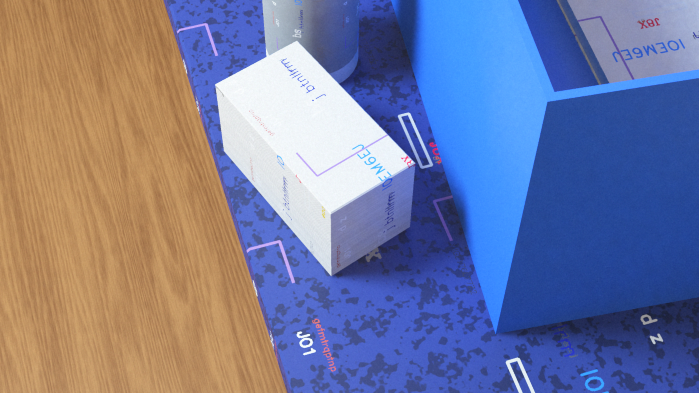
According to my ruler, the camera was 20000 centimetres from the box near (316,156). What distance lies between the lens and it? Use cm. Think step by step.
20000 centimetres can't be right, so I'll go by the picture.
Actual size ≈ 14.2 cm
Endpoints: (244, 69), (389, 239)
Size in pixels = √((389 − 244)² + (239 − 69)²) = 223 px
Focal length ≈ 1190 px
Depth = focal length × actual size ÷ size in pixels = 1190 × 14.2 ÷ 223 = 75.8 cm
